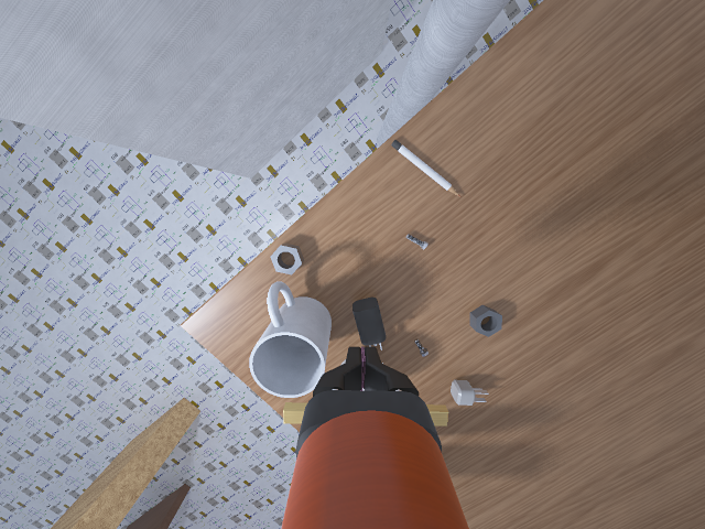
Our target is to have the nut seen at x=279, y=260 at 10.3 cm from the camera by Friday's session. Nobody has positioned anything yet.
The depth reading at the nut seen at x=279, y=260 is 29.5 cm.
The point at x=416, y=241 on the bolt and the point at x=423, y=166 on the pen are 8.3 cm apart.
